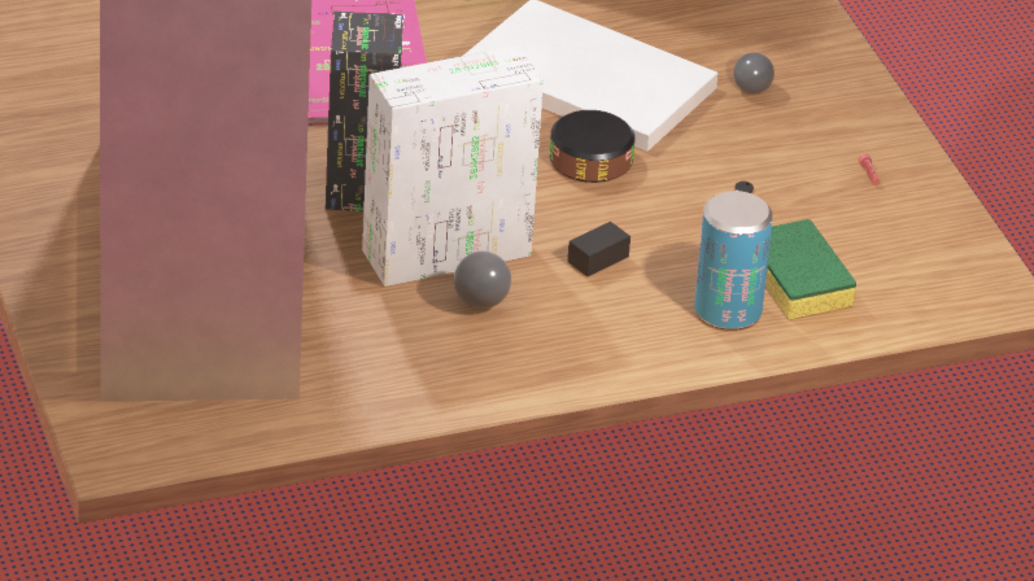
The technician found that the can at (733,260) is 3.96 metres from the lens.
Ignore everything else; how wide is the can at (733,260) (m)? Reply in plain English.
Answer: 0.06 metres
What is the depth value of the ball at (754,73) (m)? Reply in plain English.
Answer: It's 4.32 metres away.
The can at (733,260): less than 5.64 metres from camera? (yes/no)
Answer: yes
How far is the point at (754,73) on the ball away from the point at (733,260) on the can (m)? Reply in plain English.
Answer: 0.39 metres
